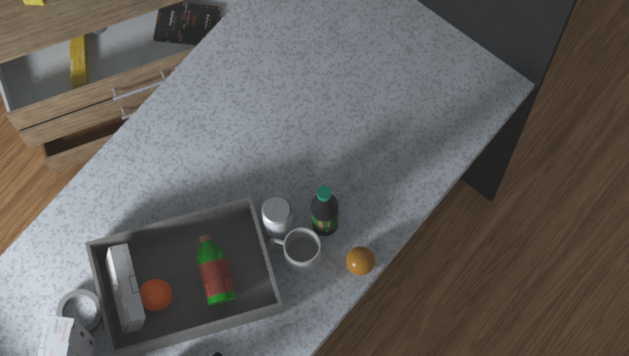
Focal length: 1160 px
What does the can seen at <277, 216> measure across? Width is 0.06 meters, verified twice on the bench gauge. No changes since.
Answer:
0.06 meters
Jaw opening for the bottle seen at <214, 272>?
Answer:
about 0.06 meters
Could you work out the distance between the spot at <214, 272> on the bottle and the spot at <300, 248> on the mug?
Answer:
about 0.2 meters
